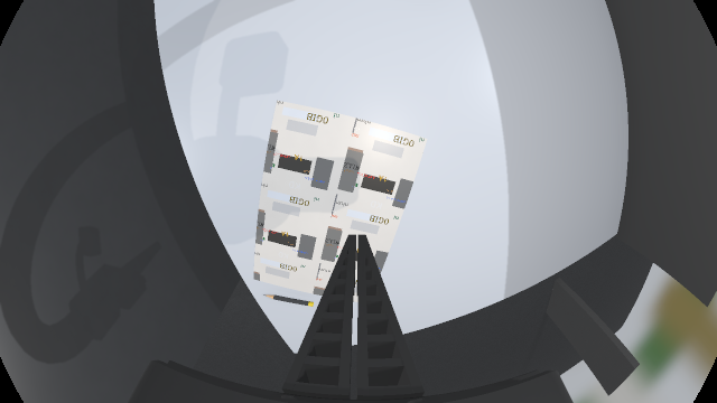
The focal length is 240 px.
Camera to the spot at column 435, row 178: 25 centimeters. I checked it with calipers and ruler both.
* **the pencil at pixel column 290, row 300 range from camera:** 29.2 centimeters
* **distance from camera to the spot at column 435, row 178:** 25 centimeters
